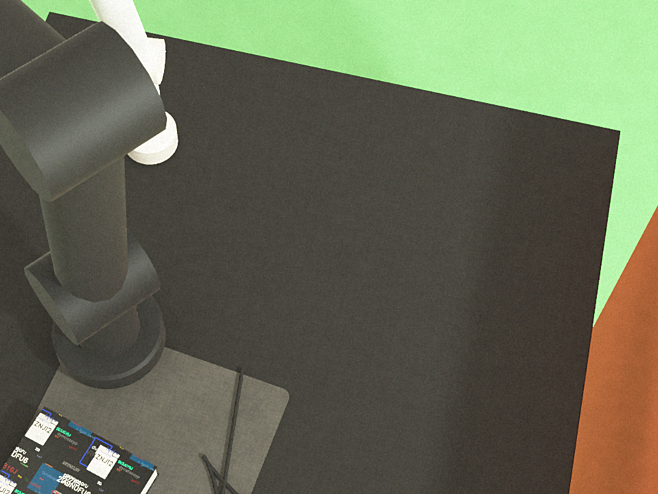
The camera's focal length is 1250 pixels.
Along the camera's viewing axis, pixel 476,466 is 1455 mm out.
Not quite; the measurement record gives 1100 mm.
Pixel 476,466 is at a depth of 1100 mm.
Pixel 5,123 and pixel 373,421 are 515 mm apart.
